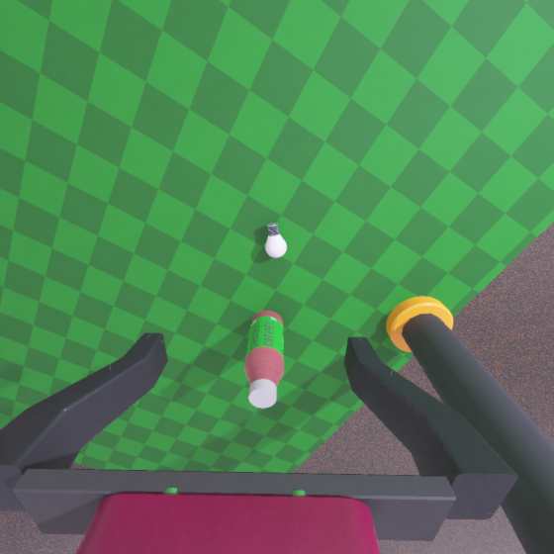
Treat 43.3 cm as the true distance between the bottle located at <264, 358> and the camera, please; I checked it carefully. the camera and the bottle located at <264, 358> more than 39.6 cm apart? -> Yes.
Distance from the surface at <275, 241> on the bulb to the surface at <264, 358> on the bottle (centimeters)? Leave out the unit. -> 19
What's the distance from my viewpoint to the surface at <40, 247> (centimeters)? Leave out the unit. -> 49.6
